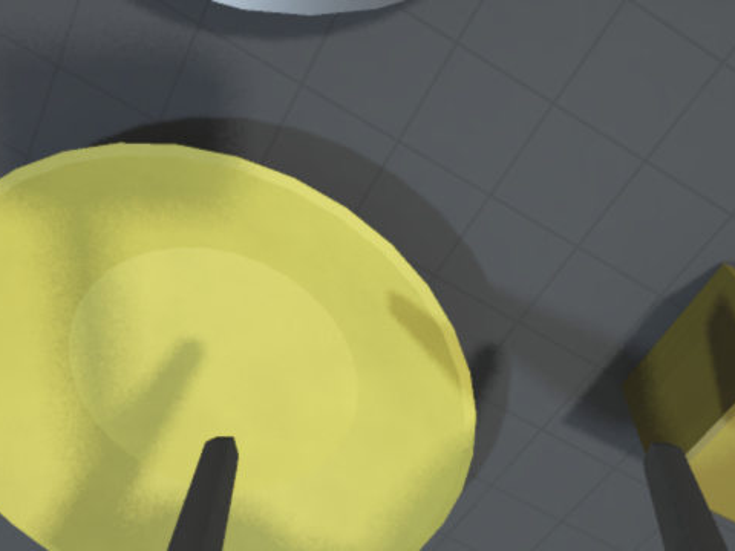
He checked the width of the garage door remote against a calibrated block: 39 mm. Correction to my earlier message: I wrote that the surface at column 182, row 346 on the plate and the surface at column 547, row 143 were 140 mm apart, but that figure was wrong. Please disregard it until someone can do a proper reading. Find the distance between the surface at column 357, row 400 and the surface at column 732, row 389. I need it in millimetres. 107
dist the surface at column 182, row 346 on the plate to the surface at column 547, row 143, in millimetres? 124
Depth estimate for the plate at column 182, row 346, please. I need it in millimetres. 215
